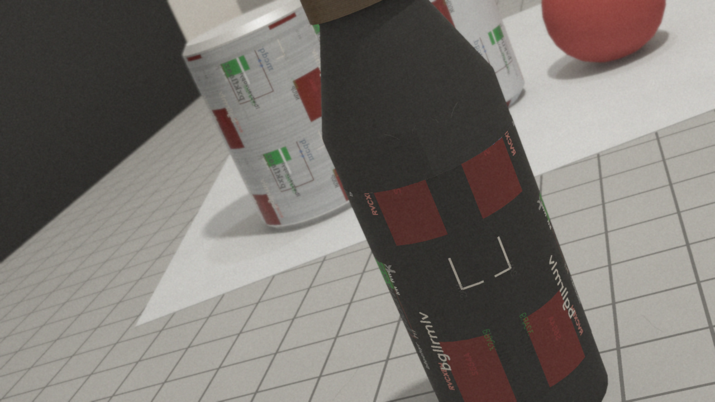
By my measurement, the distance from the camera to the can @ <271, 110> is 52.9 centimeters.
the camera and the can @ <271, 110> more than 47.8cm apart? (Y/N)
Y.

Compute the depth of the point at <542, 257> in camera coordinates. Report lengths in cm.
26.7cm.

